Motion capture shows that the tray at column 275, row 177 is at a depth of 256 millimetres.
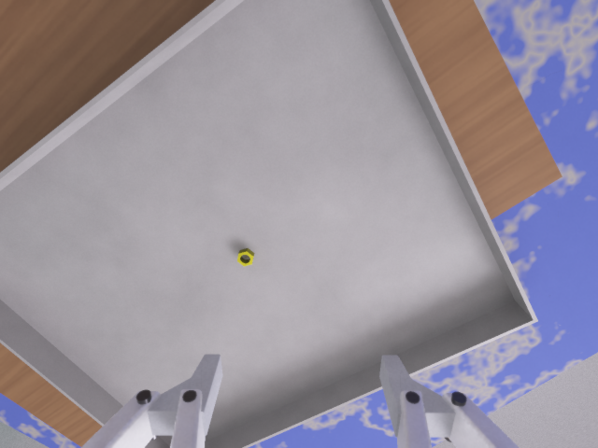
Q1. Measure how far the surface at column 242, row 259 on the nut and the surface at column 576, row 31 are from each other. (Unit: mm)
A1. ~270 millimetres

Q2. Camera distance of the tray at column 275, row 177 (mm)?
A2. 256 millimetres

